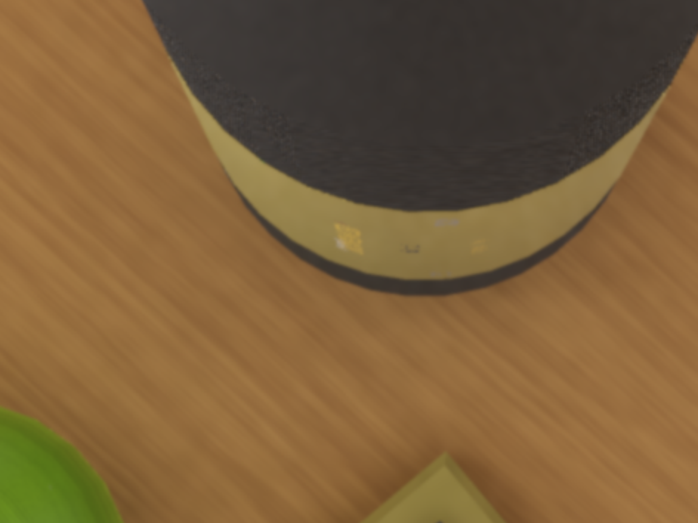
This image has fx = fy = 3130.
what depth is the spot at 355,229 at Around 0.508 m.
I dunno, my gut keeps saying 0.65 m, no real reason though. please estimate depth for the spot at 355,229 Around 0.508 m.
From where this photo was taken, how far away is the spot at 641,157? Around 0.624 m.
